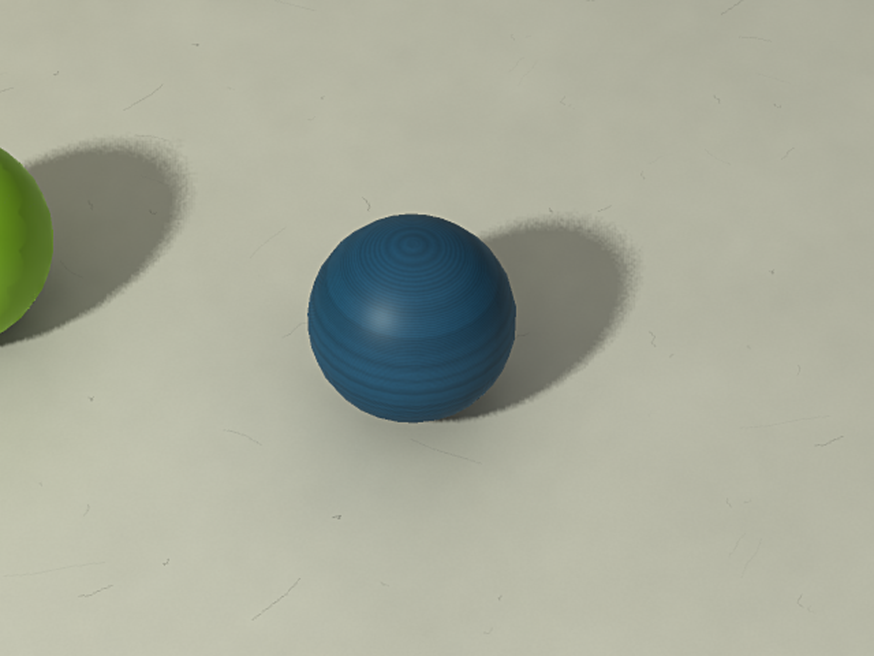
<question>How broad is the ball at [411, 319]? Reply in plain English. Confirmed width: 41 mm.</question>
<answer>41 mm</answer>
